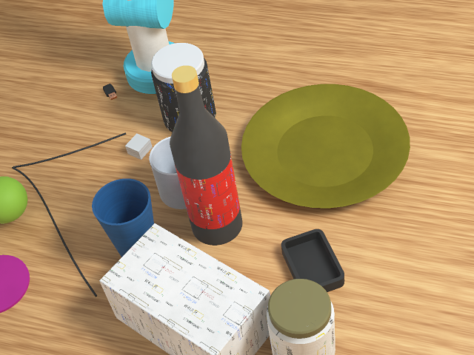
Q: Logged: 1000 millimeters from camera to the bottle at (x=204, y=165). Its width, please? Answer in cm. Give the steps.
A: Depth = 100.0 cm (your figure)
Endpoints: (174, 160), (229, 149)
Apparent size = √((229 - 174)² + (160 - 149)²) = 56 px
Focal length ≈ 770 px
Real size = depth · apparent size / focal length = 100.0 · 56 / 770 = 7.3 cm
